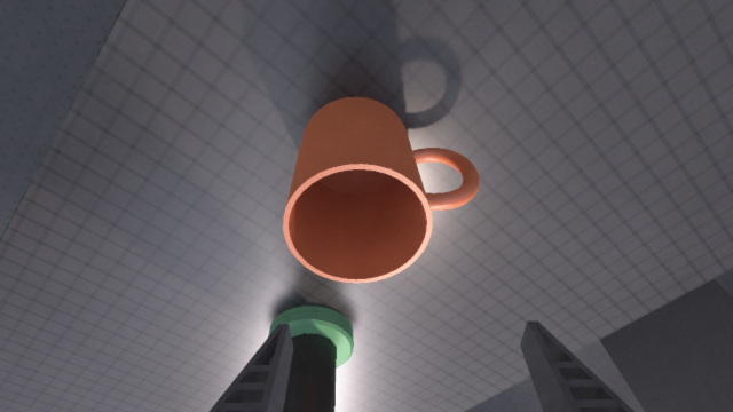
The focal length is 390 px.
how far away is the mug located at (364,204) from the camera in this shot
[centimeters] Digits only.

30.2

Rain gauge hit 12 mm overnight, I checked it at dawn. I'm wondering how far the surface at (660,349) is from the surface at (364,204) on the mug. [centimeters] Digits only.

127.8

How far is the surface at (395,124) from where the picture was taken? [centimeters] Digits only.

25.9

